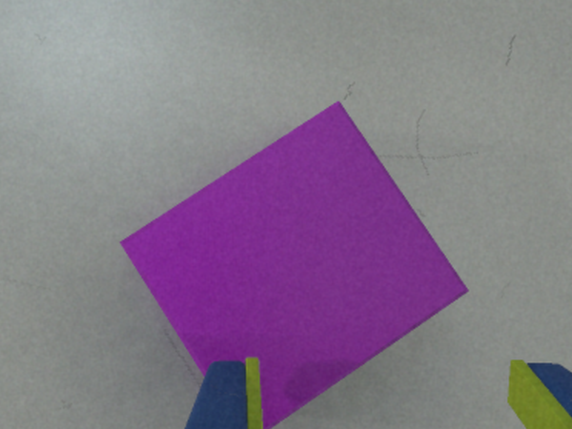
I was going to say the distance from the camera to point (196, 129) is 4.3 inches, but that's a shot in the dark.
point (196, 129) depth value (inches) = 5.8
